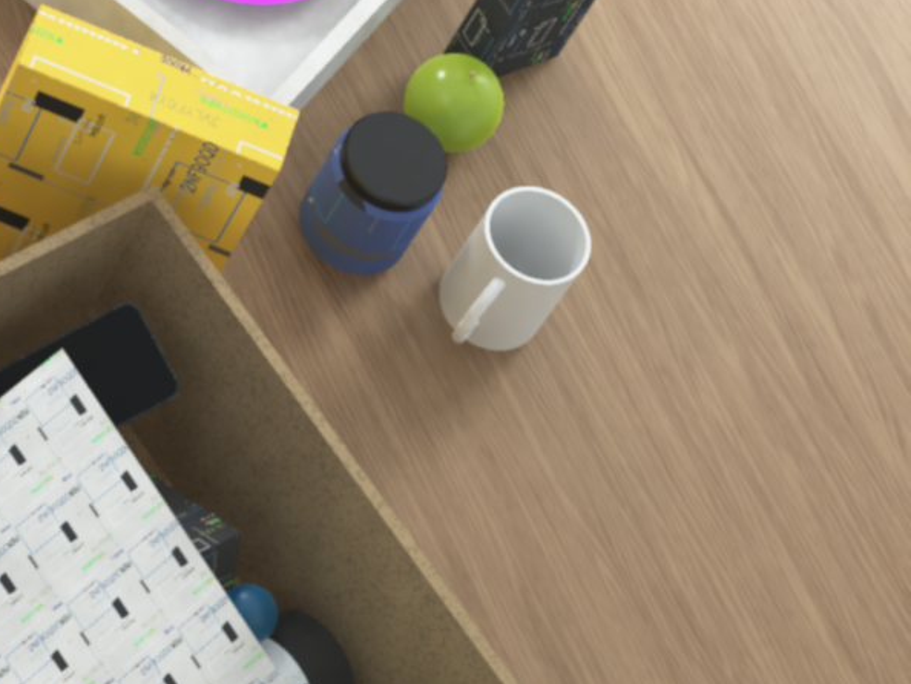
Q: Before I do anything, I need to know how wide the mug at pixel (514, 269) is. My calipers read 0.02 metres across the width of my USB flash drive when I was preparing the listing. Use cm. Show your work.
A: Distance: about 328.1 cm
Edge pixels: (467, 241), (557, 303)
Apparent size = sqrt((557 - 467)^2 + (303 - 241)^2) = 109 px
Focal length: about 4410 px
True size = distance * apparent size / focal length = 328.1 * 109 / 4410 = 8.1 cm
